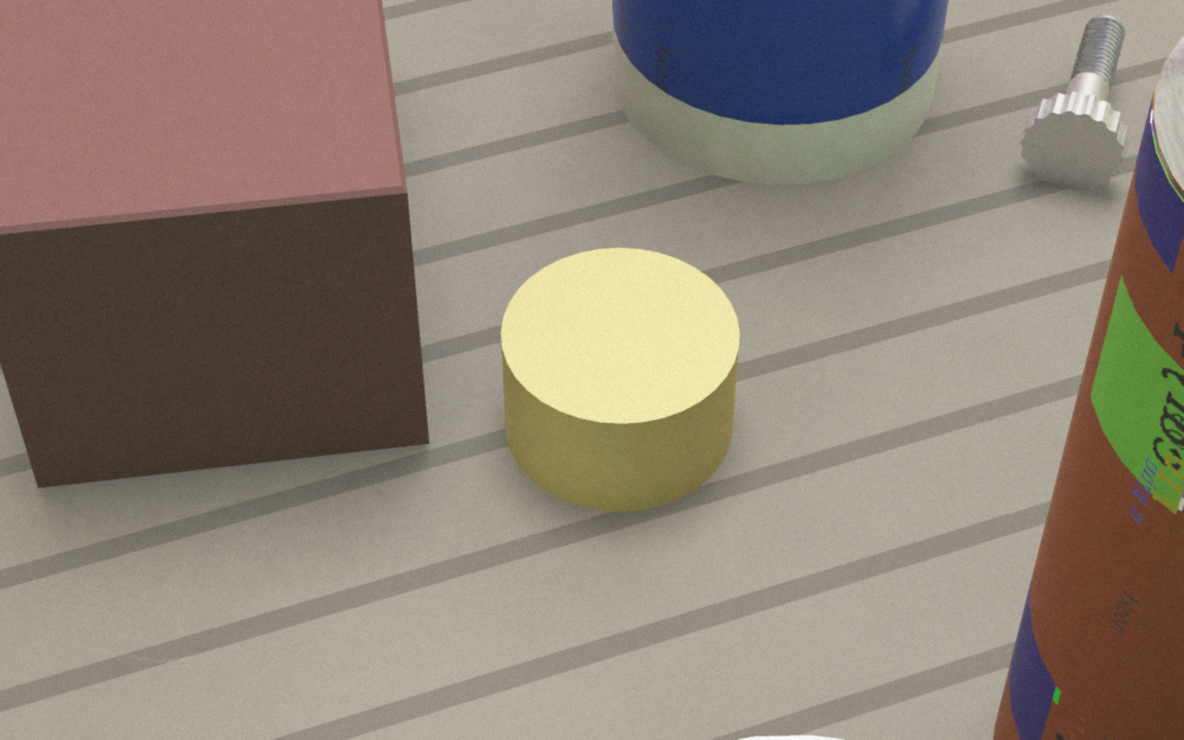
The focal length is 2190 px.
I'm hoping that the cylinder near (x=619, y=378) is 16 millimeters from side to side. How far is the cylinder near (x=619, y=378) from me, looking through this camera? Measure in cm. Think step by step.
Physical size ≈ 3.7 cm
Endpoints: (503, 379), (735, 379)
Size in pixels = 735 - 503 = 232 px
Depth = focal length * physical size / size in pixels = 2190 * 3.7 / 232 = 34.9 cm
